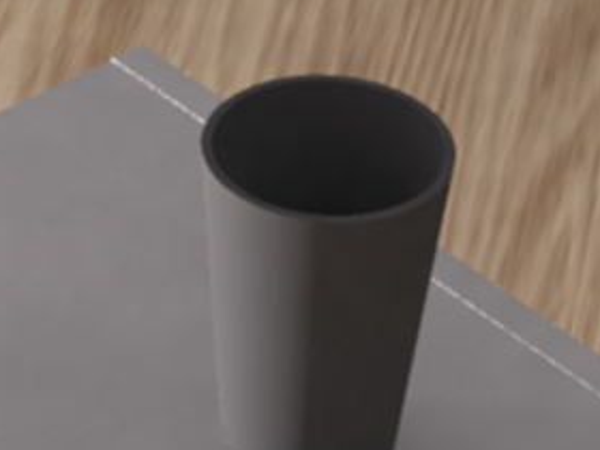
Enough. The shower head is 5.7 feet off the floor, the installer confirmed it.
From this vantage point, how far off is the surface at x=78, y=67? 8.2 feet
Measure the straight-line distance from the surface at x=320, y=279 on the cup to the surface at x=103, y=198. 0.6 feet
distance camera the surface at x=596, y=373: 4.5 feet
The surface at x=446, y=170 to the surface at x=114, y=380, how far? 0.5 feet
